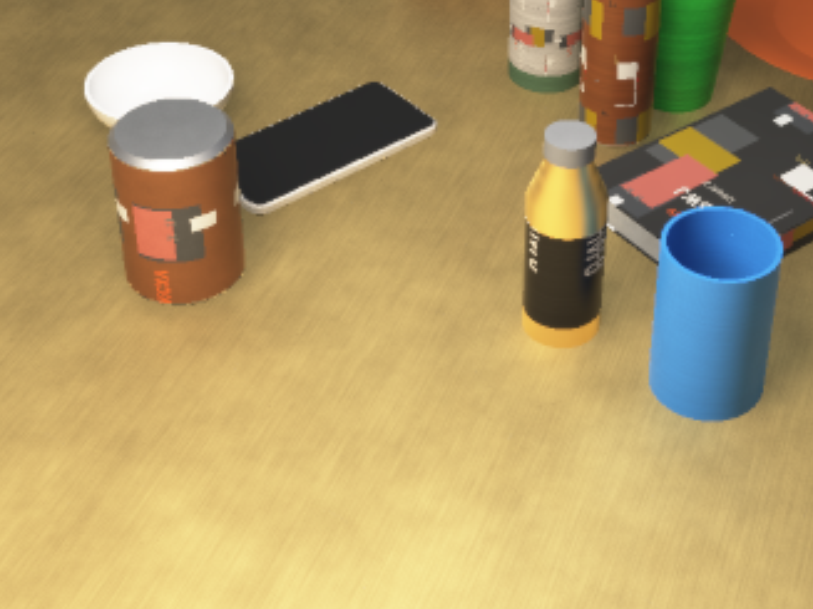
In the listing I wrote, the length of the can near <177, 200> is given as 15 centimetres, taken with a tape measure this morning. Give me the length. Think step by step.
Real span = 15.0 cm (given)
No estimate is needed, so the answer is 15.0 cm.
